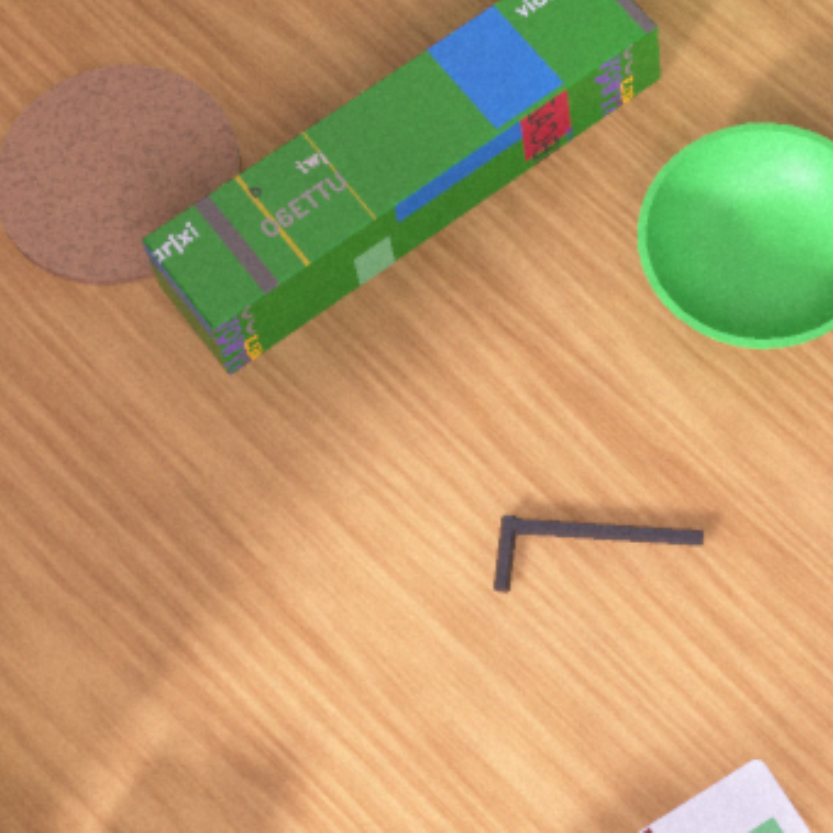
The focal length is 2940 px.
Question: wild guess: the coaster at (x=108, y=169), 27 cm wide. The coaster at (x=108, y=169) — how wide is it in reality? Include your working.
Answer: Depth ≈ 102.2 cm
Edges: (31, 261), (183, 79)
Size in pixels = √((183 − 31)² + (261 − 79)²) = 237 px
Real size = depth × size in pixels / focal length = 102.2 × 237 / 2940 = 8.2 cm
